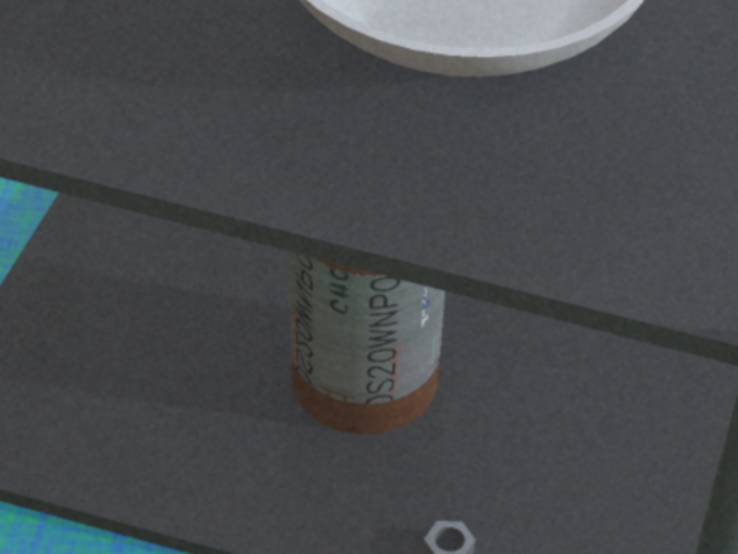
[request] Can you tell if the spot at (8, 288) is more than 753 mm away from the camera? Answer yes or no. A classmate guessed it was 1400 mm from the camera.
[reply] No
